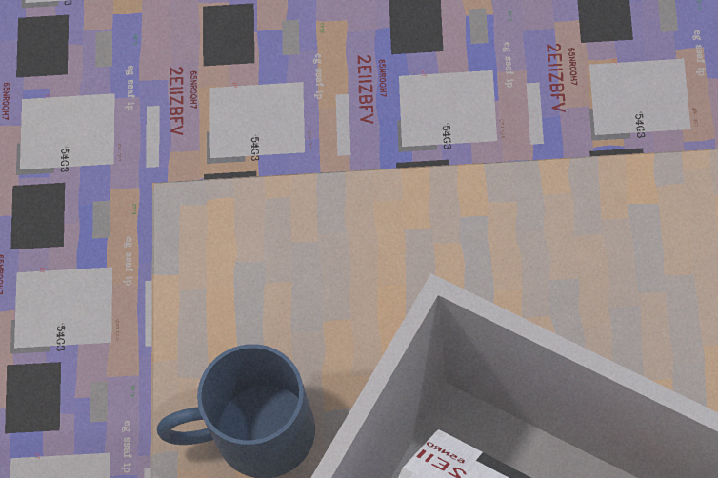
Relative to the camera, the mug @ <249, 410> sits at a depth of 1.29 metres.
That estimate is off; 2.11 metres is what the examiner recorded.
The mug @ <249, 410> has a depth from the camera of 2.11 metres.
